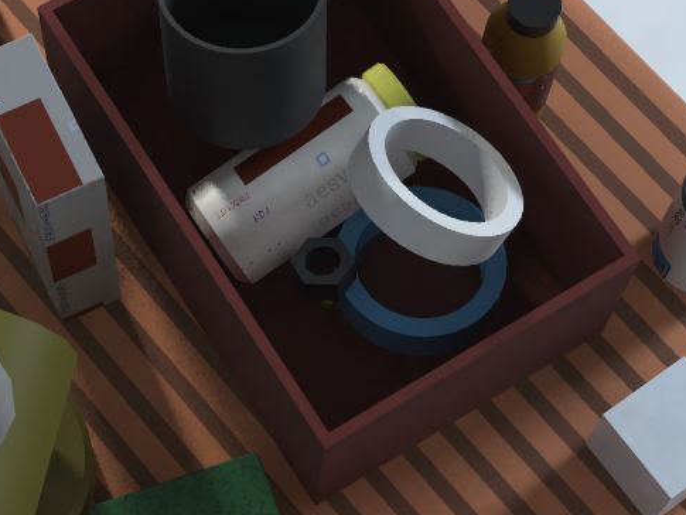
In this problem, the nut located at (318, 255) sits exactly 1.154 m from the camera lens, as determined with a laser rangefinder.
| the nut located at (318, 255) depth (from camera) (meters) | 1.154 |
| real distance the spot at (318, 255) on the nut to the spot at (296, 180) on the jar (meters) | 0.048 |
